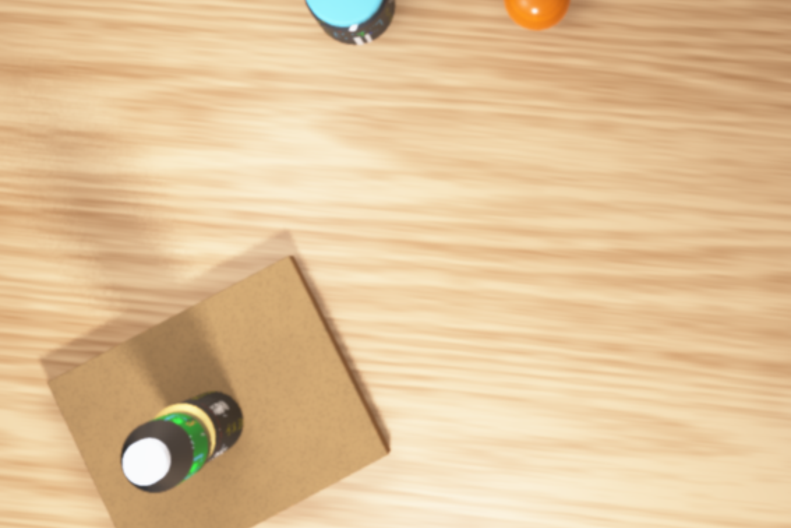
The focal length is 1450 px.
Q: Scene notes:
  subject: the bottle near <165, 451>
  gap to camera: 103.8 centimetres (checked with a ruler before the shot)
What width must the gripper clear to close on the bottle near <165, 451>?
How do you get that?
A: Depth = 103.8 cm (your figure)
Opposite edges: (151, 421), (181, 481)
Size in the image = √((181 - 151)² + (481 - 421)²) = 67 px
True size = depth · size in the image / focal length = 103.8 · 67 / 1450 = 4.8 cm
